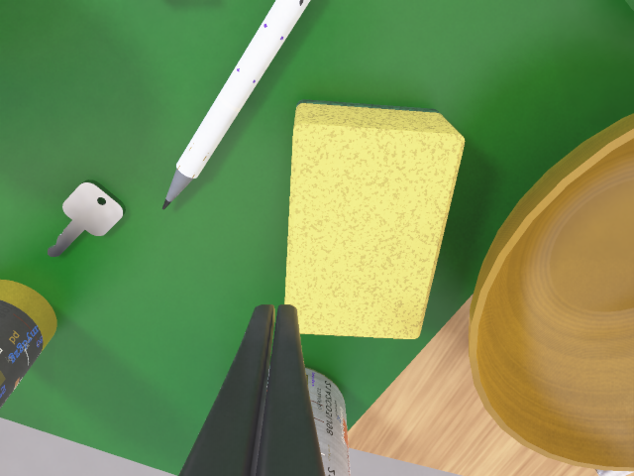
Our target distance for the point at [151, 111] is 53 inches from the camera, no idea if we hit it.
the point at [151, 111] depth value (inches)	7.7
